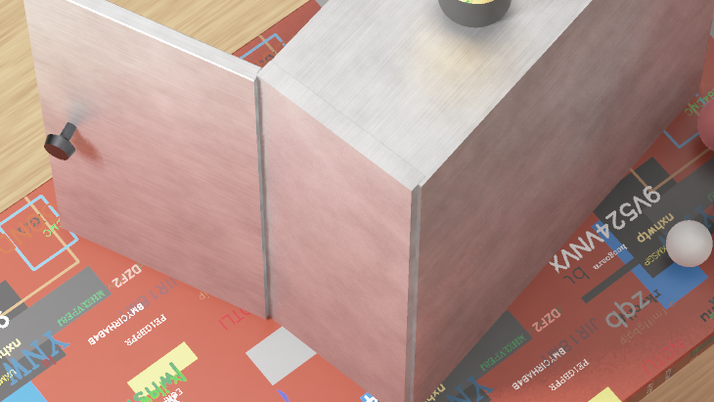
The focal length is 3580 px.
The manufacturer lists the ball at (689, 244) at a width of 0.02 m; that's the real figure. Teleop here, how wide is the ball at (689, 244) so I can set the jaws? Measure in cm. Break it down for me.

True span = 2.0 cm, as given
So the width is 2.0 cm.
